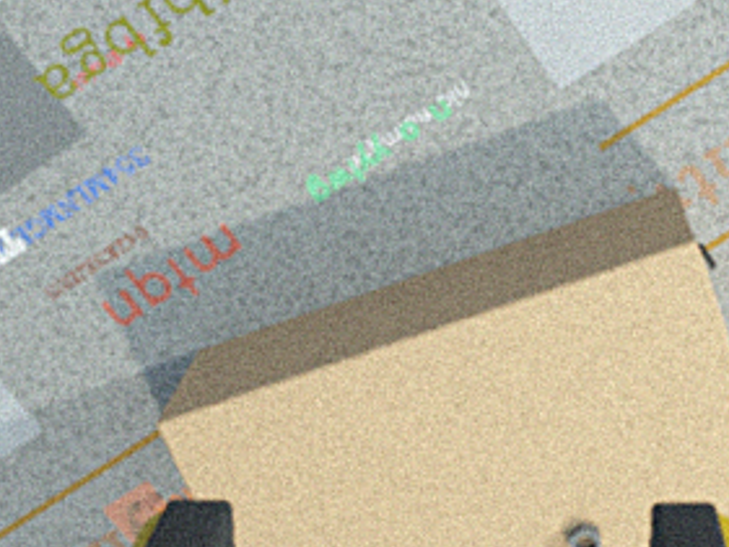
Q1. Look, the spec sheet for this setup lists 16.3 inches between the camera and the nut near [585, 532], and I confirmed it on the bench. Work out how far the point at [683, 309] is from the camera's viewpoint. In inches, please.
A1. 15.4 inches

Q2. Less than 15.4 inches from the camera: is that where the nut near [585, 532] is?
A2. no

